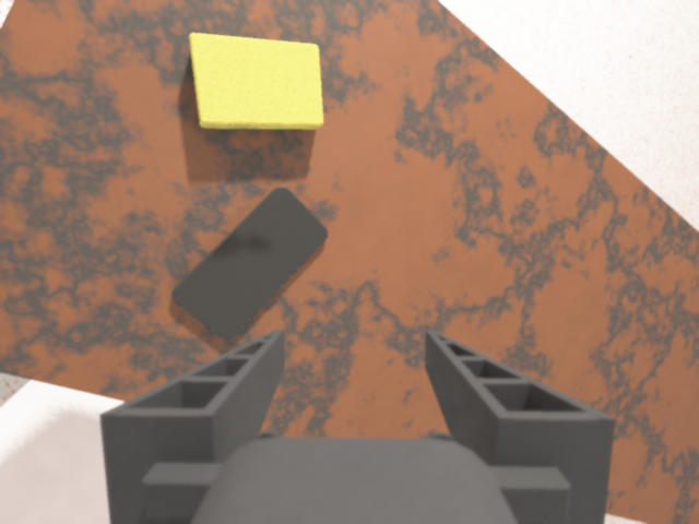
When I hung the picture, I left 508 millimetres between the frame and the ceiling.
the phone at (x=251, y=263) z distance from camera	359 millimetres
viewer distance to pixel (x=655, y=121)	1546 millimetres
